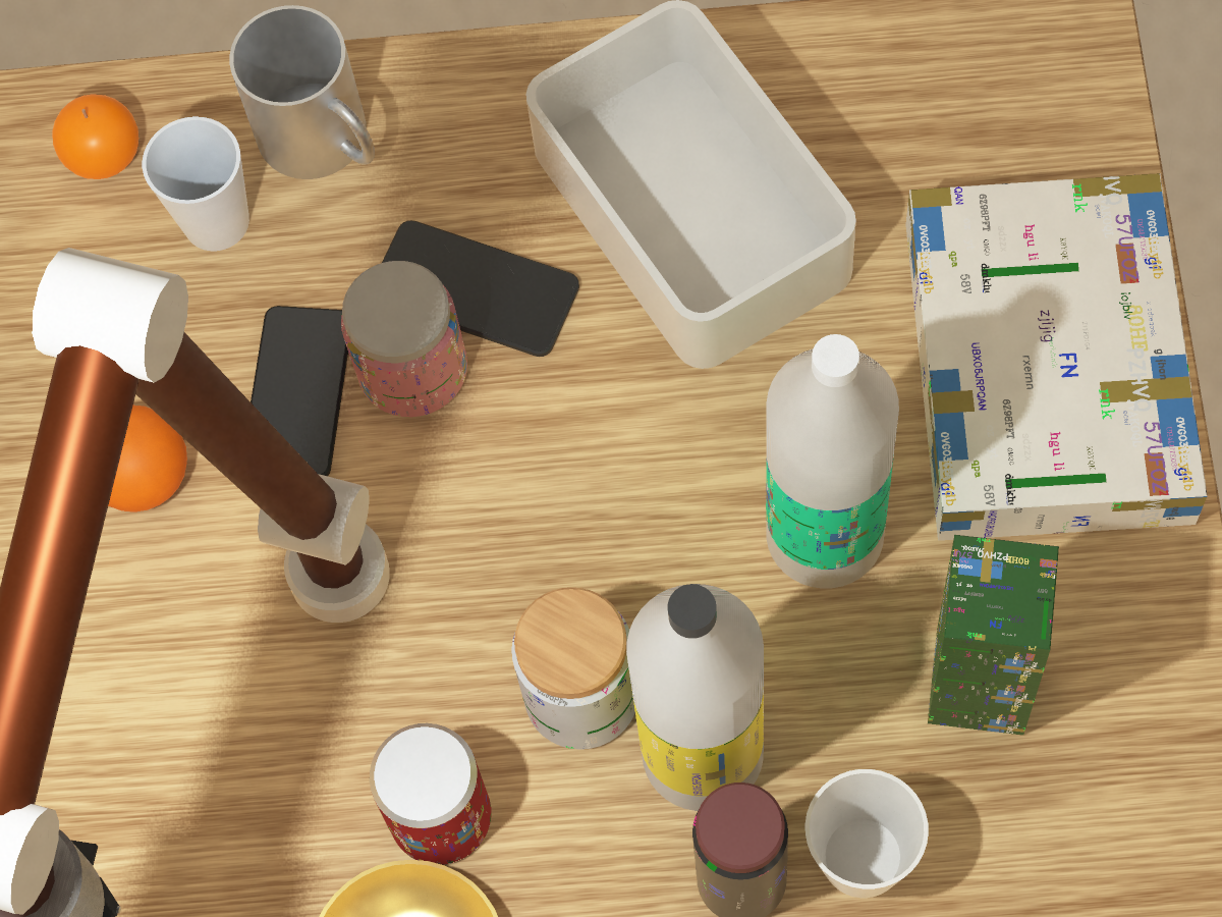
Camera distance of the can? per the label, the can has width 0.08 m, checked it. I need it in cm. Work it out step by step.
Real size = 8.0 cm (given)
Endpoints: (382, 813), (480, 774)
Size in the image = √((480 − 382)² + (813 − 774)²) = 105 px
Focal length ≈ 2610 px
Distance from the camera = focal length × real size ÷ size in the image = 2610 × 8.0 ÷ 105 = 198.9 cm
